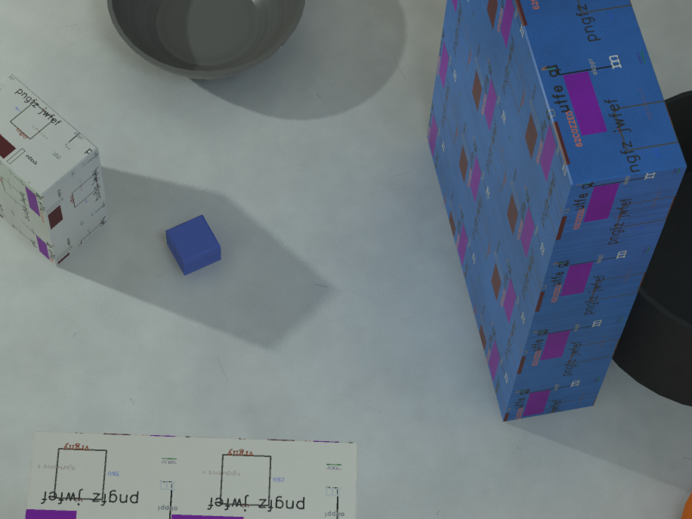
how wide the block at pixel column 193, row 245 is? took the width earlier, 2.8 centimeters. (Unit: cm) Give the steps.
True size ≈ 2.8 cm (given)
No estimate is needed, so the answer is 2.8 cm.
